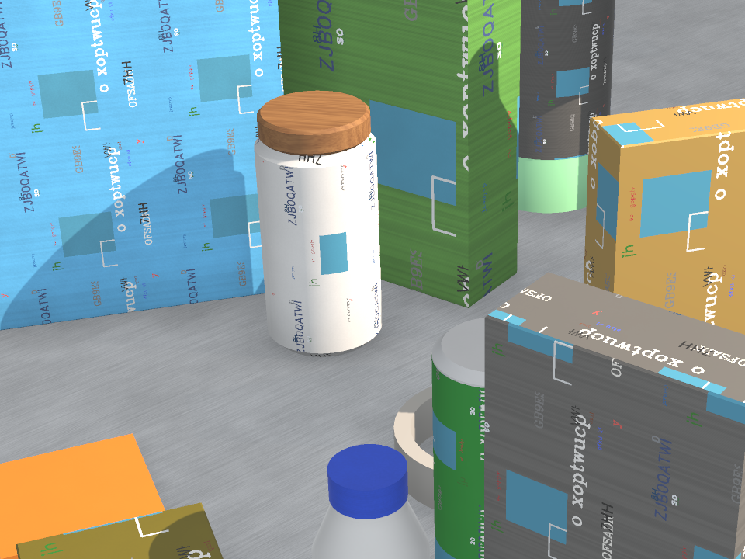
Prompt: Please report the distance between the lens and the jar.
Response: The camera is 823 millimeters from the jar.

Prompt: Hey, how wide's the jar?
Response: The jar: about 66 millimeters.

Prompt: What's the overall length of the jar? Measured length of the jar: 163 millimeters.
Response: 163 millimeters.

